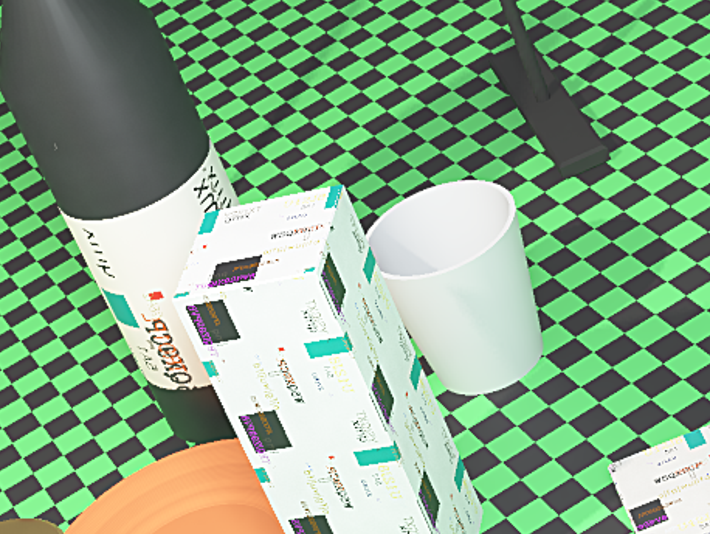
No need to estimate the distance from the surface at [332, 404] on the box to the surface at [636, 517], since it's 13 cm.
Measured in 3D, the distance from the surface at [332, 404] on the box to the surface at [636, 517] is 13 cm.
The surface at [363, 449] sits 93.3 cm from the camera.
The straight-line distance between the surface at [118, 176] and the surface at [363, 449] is 18.1 cm.
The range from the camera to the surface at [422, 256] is 109.7 cm.
